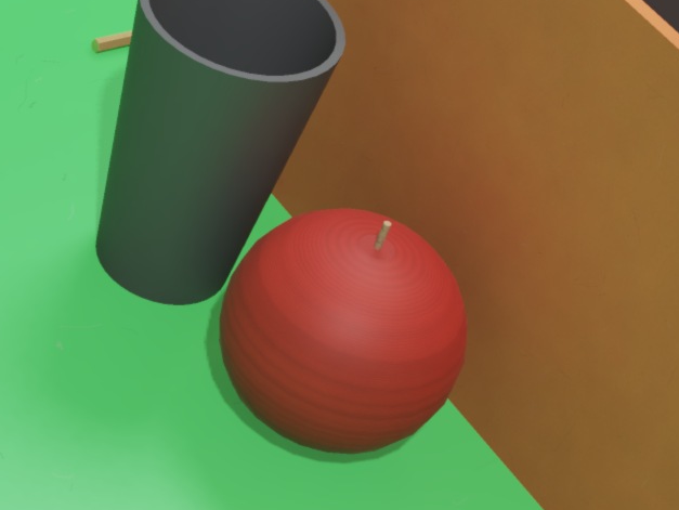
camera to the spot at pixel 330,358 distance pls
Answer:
64.3 centimetres
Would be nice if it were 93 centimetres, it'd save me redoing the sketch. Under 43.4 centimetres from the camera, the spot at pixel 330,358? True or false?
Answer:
false
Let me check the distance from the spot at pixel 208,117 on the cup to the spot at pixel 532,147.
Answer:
10.4 centimetres
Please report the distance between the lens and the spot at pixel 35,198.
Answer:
74.2 centimetres
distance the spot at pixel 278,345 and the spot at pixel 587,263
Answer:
10.1 centimetres
